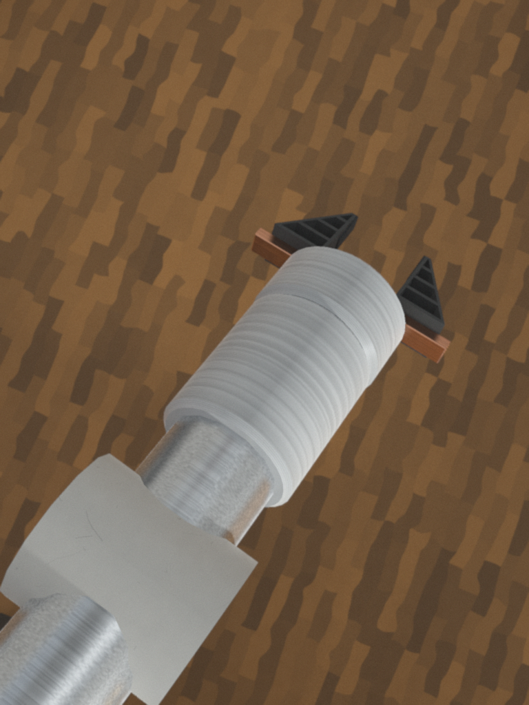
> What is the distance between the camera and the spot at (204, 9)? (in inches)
59.4
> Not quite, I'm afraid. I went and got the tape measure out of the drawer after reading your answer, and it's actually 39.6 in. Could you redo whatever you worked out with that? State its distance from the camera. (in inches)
39.6
